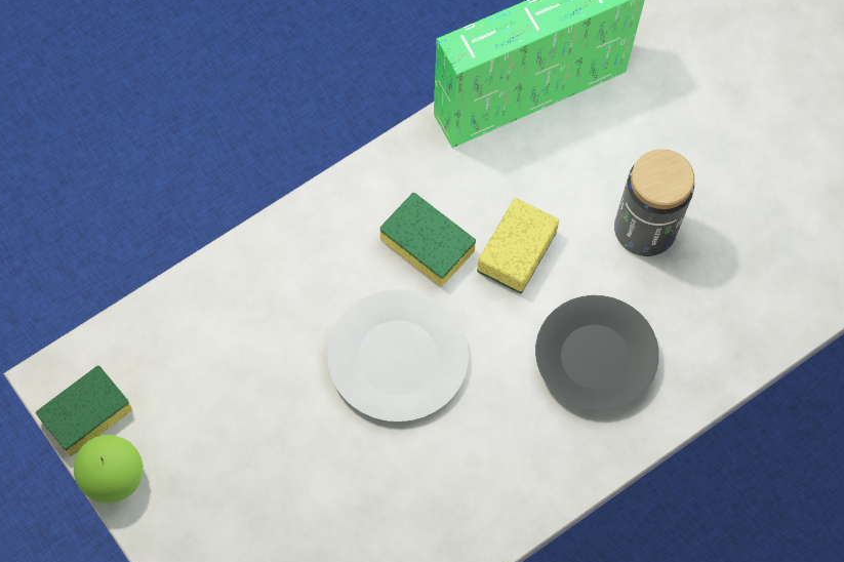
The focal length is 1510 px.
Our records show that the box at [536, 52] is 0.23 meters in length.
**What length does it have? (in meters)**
No need to estimate: it's 0.23 meters.

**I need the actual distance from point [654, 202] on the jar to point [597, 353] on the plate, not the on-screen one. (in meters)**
I get 0.17 meters.

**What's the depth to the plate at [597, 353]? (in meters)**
The depth is 1.55 meters.

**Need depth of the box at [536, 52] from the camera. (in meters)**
Depth: 1.52 meters.

